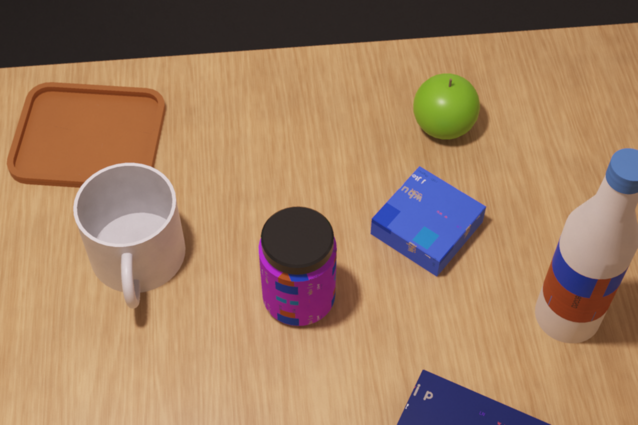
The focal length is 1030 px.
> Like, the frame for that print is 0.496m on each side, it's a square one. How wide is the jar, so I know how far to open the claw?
I'd put it at 0.065m.
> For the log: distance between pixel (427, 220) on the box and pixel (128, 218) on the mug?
I get 0.289m.
